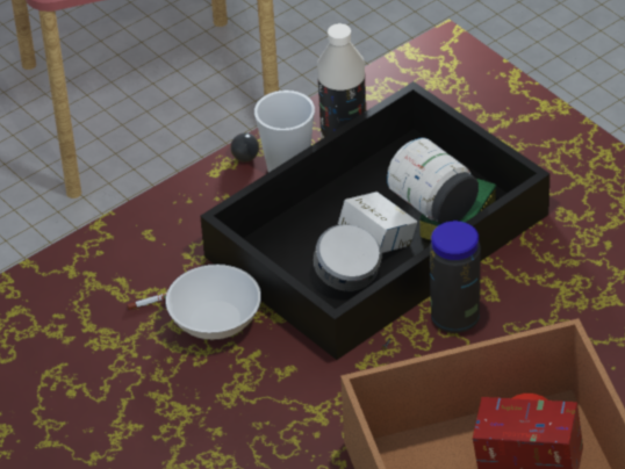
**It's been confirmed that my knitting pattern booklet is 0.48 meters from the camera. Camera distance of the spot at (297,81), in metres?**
4.82 meters

